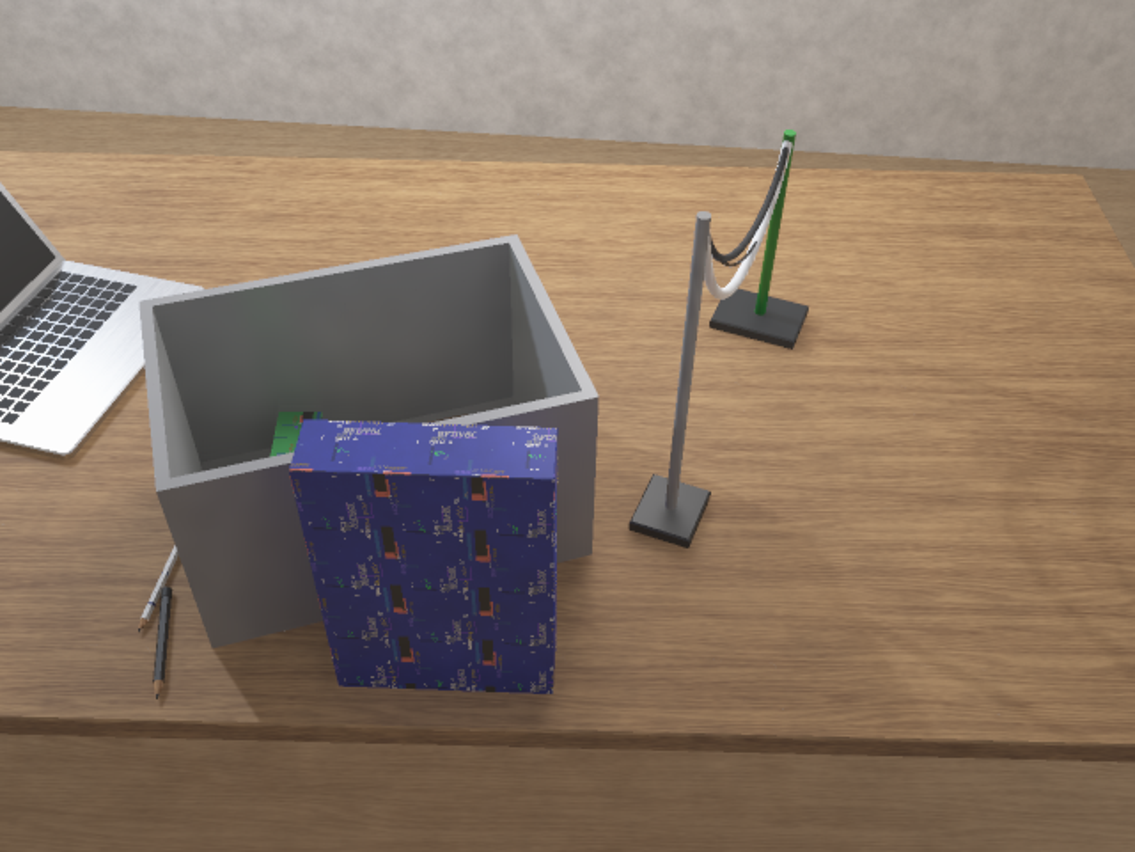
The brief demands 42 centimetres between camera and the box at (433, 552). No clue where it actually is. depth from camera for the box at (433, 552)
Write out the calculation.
Actual size ≈ 19.8 cm
Edges: (310, 552), (556, 561)
Apparent size = √((556 − 310)² + (561 − 552)²) = 246 px
Focal length ≈ 1140 px
Distance from the camera = focal length × actual size / apparent size = 1140 × 19.8 / 246 = 91.8 cm
